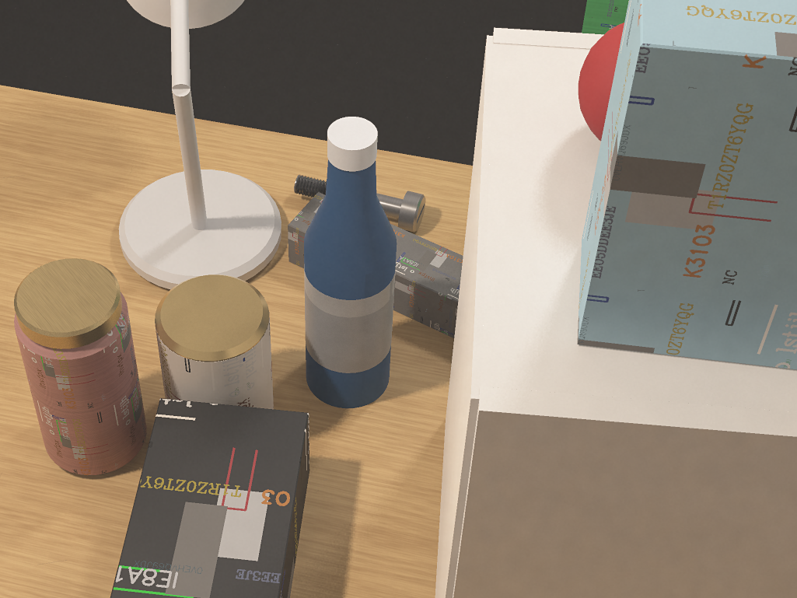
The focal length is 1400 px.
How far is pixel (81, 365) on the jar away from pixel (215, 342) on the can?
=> 86 mm
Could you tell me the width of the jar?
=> 68 mm
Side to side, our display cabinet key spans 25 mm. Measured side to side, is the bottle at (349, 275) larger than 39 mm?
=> Yes
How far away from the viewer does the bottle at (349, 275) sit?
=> 885 mm
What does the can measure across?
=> 71 mm
